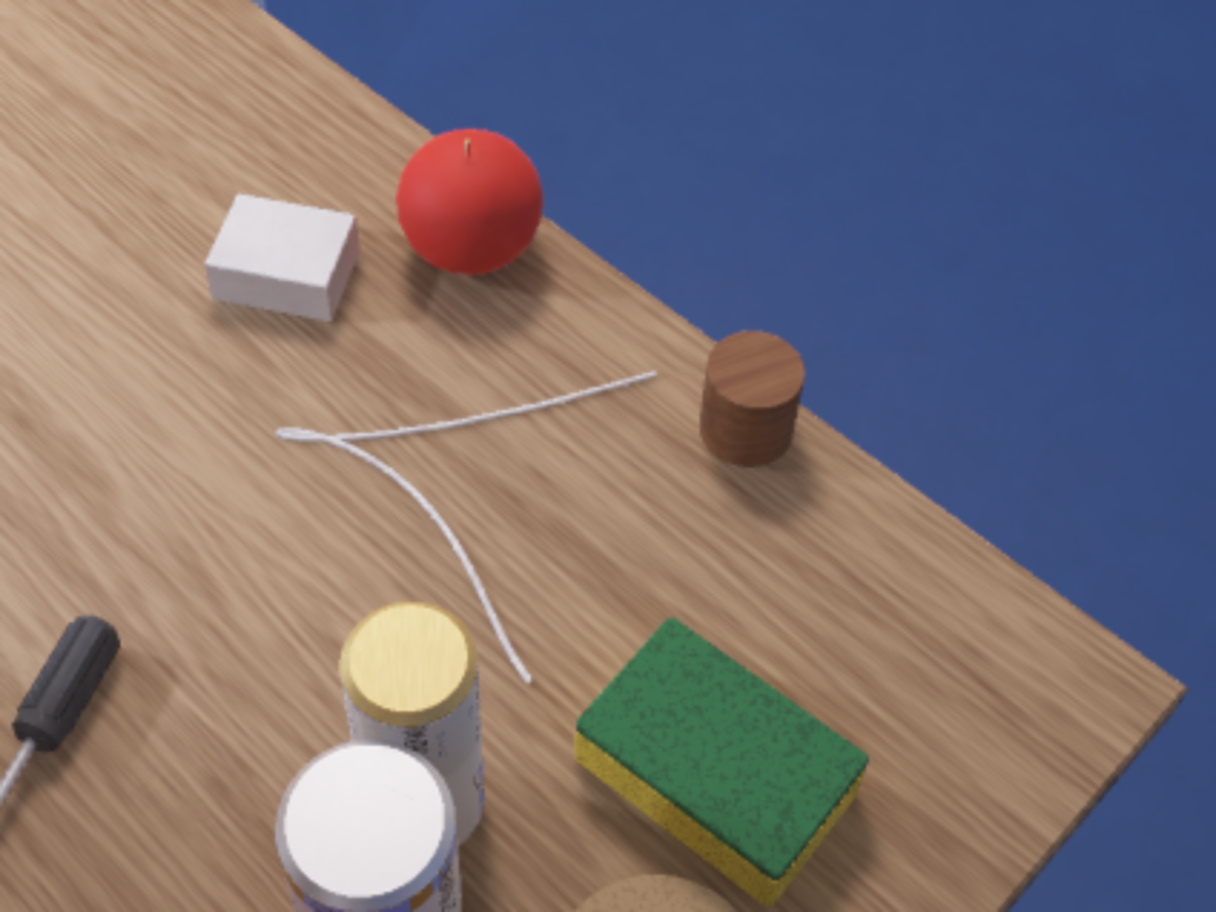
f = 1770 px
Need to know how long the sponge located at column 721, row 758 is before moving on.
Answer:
Around 11 centimeters.
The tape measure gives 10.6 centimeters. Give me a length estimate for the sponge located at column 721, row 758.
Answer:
10.6 centimeters.
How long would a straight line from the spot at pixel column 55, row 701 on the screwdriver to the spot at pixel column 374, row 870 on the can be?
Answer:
Around 20.9 centimeters.
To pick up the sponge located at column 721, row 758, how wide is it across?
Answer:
Around 7.4 centimeters.
